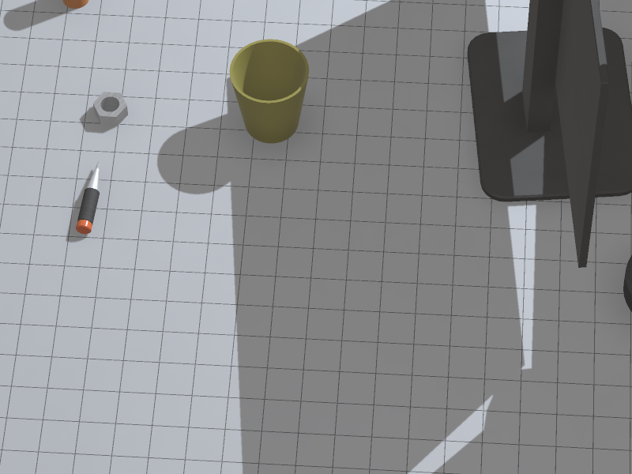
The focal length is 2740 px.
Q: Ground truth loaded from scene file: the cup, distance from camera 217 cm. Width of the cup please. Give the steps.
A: Distance = 217.0 cm (as stated)
Edges: (235, 91), (304, 91)
Size in the image = 304 − 235 = 69 px
True size = distance × size in the image ÷ focal length = 217.0 × 69 ÷ 2740 = 5.5 cm
